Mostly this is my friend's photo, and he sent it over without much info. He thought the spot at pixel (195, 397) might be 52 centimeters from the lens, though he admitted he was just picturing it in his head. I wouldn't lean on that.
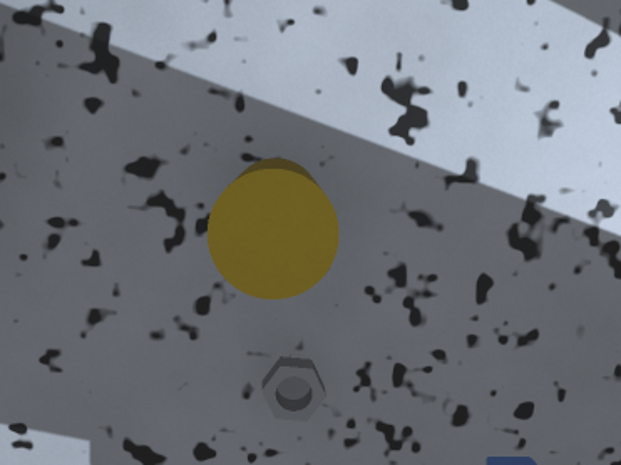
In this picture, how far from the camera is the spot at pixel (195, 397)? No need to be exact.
19 centimeters
